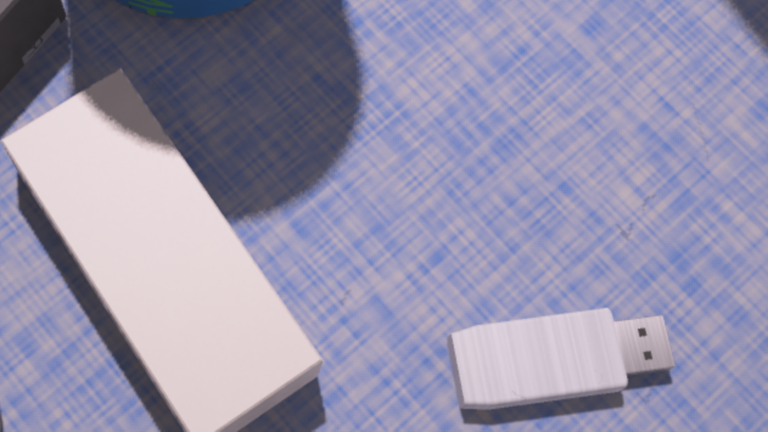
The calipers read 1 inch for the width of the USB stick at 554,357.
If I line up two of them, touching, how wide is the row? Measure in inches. 2 inches
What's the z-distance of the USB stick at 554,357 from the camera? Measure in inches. ~15 inches
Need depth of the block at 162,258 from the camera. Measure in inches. ~14.6 inches
